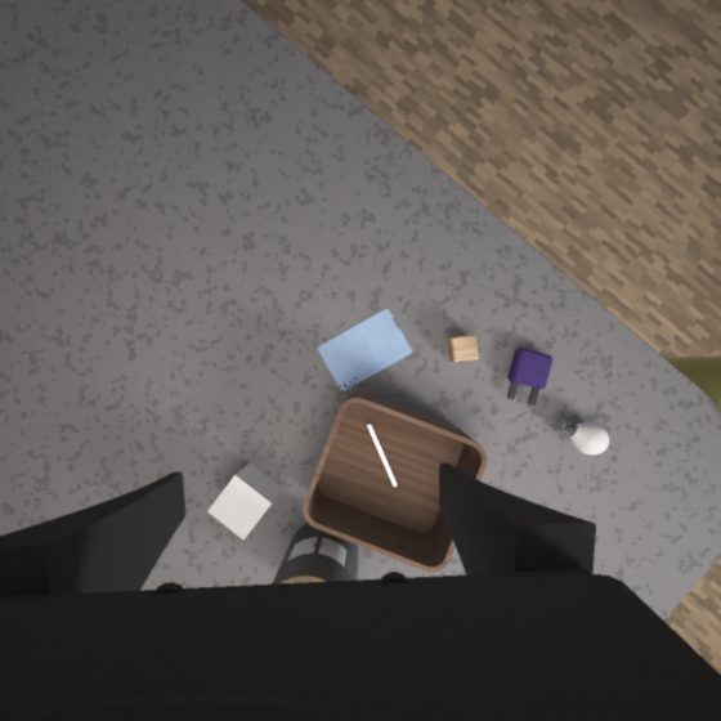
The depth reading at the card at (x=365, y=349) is 15.3 in.
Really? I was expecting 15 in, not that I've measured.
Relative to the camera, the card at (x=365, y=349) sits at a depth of 15.3 in.
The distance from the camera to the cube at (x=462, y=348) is 14.2 in.
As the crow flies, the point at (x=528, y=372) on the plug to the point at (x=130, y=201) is 17.9 in.
